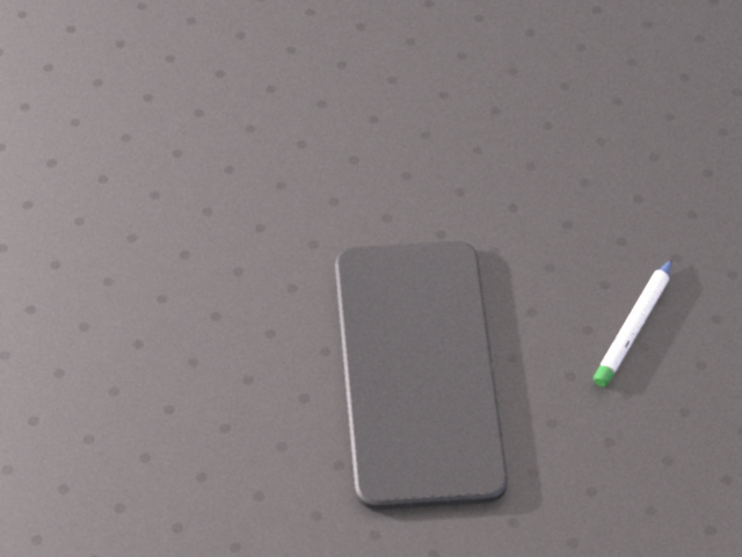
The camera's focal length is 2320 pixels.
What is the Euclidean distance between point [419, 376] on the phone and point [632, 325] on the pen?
It's about 0.117 meters.

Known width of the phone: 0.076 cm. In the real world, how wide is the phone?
I think there's been a mix-up: it looks like 0.076 meters, not 0.076 cm.

